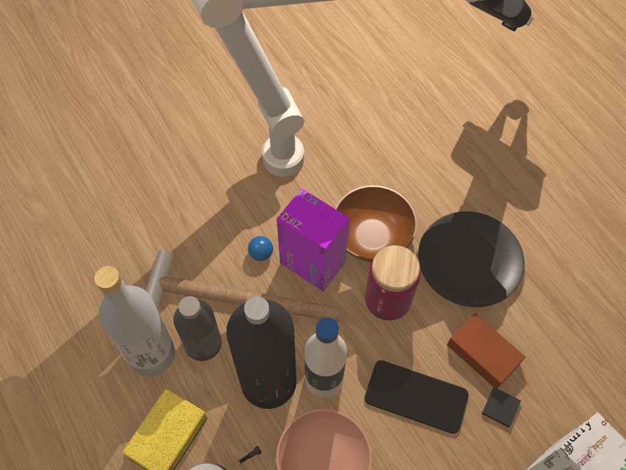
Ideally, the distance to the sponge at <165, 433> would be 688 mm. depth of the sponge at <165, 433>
The camera depth at the sponge at <165, 433> is 1112 mm.
